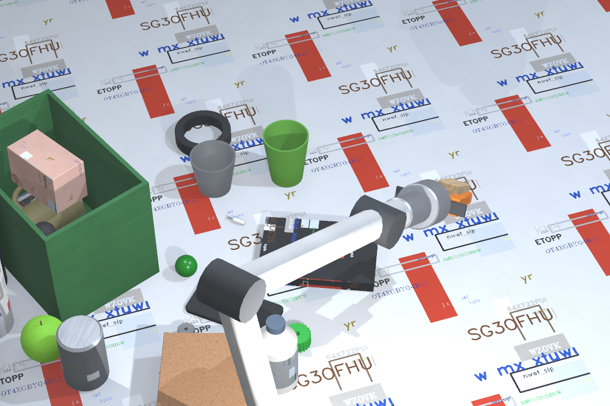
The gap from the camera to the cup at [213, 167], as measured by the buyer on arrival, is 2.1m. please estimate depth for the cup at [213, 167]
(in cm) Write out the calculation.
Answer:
Depth ≈ 210.0 cm (from the question)
So the depth is 210.0 cm.
